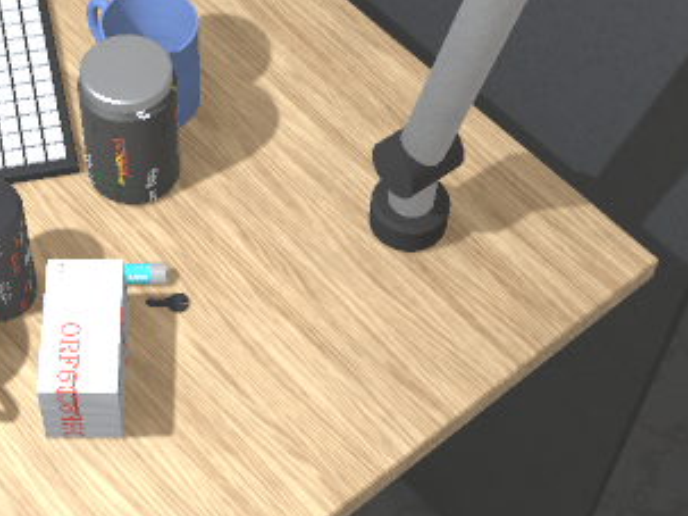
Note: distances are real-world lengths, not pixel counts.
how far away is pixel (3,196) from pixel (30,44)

It comes to 0.28 m.

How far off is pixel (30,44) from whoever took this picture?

Maybe 1.46 m.

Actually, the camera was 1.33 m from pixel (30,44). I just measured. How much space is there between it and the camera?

From what you told me, 1.33 m.

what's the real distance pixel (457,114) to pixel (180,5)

0.29 m

